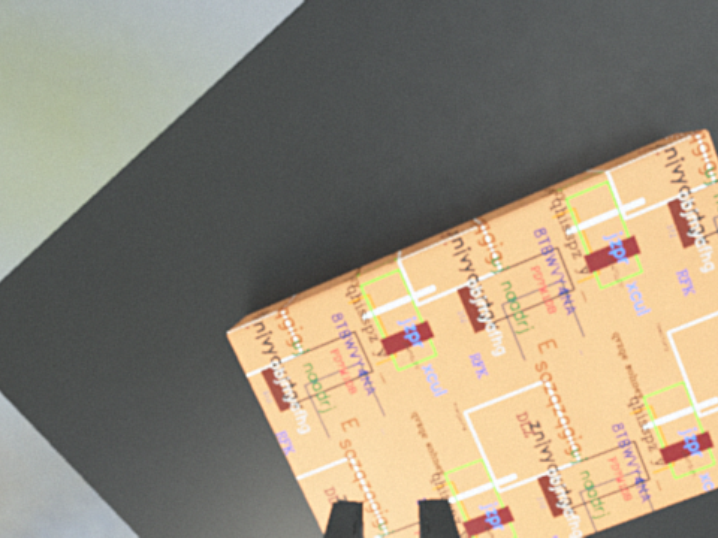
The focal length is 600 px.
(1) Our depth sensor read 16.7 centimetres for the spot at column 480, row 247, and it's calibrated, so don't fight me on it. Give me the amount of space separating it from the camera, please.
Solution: The depth is 16.7 centimetres.
